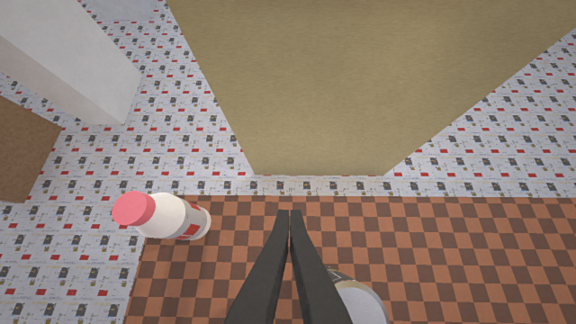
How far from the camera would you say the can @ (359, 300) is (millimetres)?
149
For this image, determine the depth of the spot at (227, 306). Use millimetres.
261
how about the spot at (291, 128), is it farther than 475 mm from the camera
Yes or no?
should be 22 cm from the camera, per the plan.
yes
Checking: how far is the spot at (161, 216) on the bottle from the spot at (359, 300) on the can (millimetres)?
190
